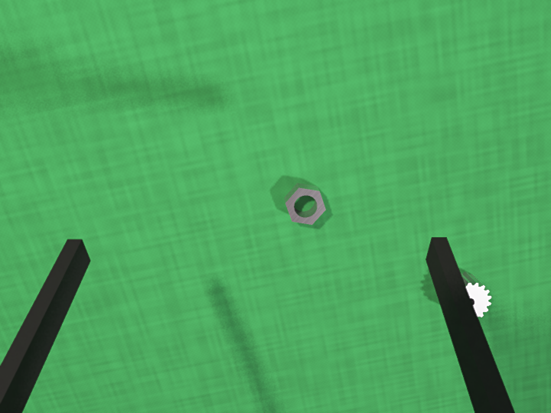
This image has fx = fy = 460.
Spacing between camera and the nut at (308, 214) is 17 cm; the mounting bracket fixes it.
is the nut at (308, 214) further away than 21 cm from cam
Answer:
Nope
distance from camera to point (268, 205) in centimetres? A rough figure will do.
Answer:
17
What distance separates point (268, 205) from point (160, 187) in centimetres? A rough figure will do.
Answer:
4
